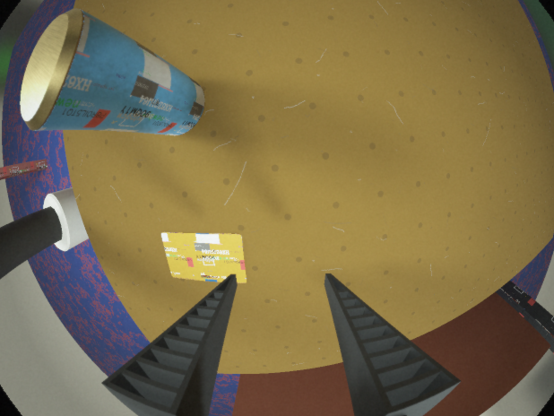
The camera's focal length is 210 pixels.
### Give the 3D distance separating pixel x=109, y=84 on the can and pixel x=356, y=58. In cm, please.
17.8

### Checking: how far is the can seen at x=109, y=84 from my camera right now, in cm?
5.3

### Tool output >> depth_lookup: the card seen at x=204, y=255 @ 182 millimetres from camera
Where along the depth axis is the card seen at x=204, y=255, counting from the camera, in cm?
18.2

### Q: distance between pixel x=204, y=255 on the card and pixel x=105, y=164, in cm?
14.9

